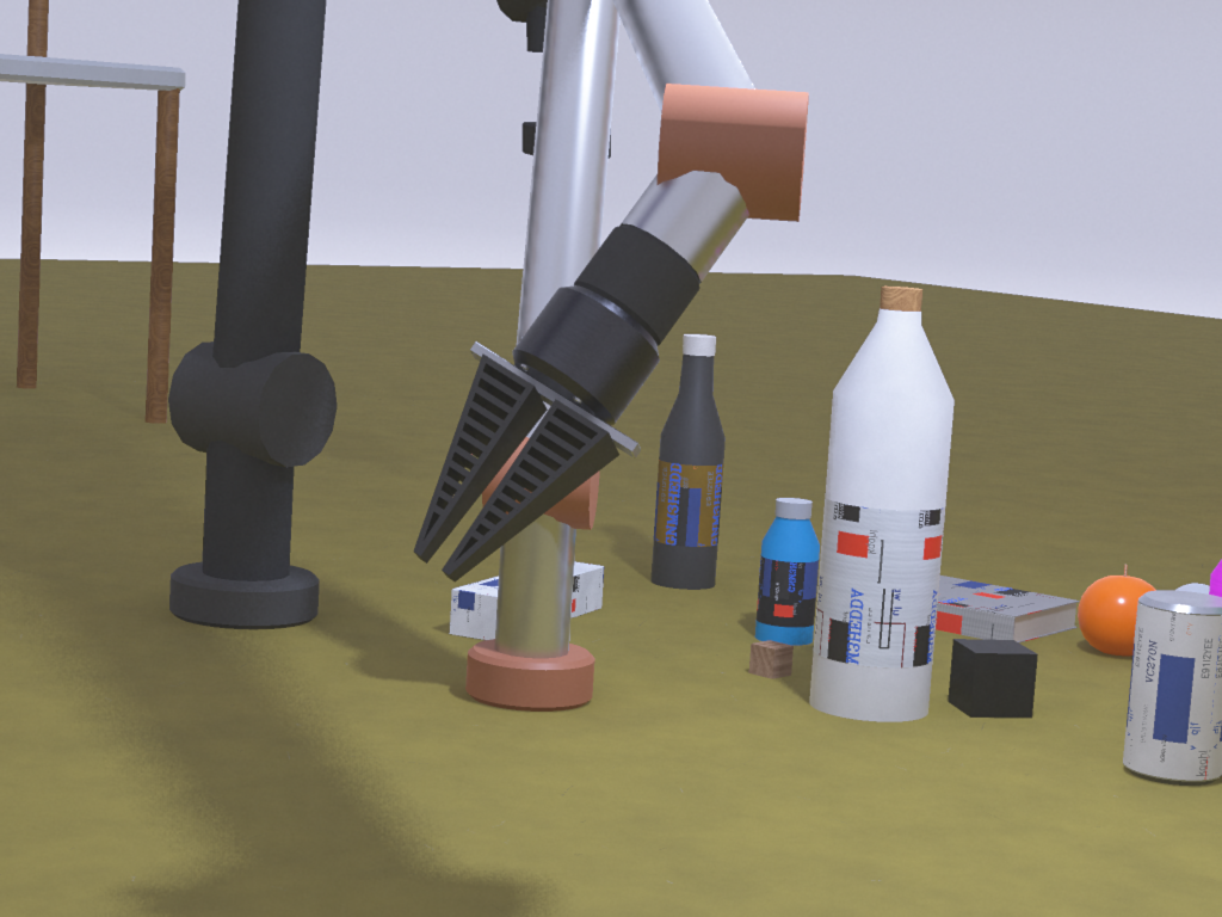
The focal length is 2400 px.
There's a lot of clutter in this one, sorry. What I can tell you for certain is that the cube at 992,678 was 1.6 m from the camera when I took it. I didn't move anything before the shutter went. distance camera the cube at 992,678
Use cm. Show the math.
Depth = 160.0 cm (your figure)
Answer: 160.0 cm
